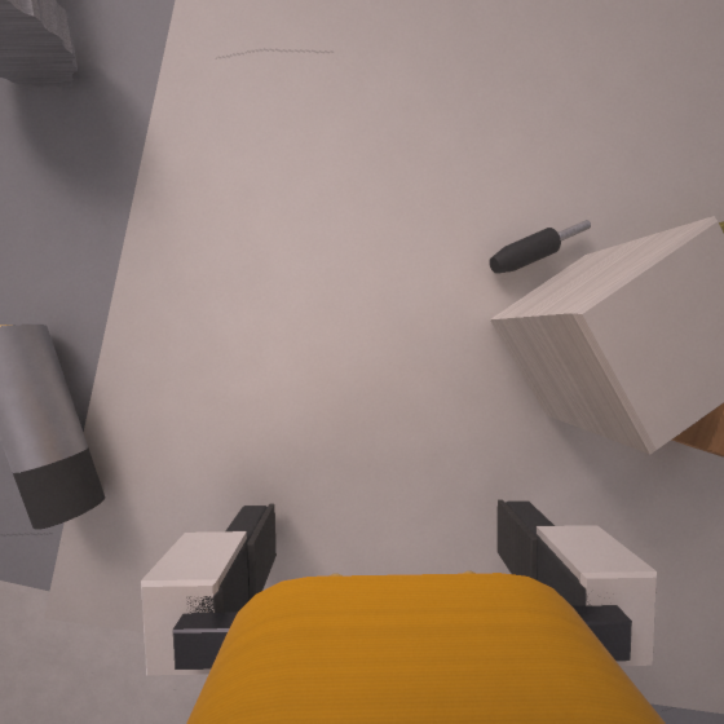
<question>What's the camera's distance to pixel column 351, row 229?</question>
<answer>5.3 inches.</answer>
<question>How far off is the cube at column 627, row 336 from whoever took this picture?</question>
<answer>3.8 inches.</answer>
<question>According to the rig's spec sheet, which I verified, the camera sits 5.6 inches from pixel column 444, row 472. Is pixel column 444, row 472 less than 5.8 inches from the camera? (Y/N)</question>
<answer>Y.</answer>
